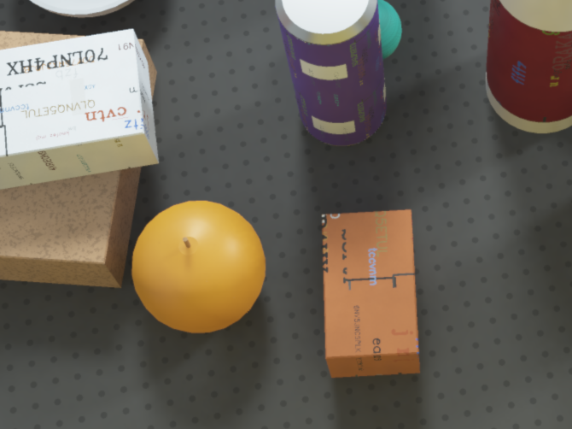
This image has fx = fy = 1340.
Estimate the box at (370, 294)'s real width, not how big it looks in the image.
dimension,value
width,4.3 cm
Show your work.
True span ≈ 4.3 cm (from the question)
Answer: 4.3 cm
